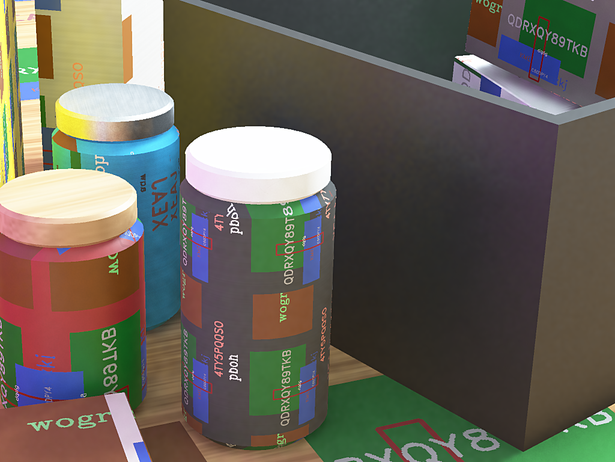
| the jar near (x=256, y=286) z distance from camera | 609 mm |
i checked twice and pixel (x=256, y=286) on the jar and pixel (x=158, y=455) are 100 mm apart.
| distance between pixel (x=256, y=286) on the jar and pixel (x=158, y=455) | 100 mm |
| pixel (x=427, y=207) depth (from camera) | 645 mm |
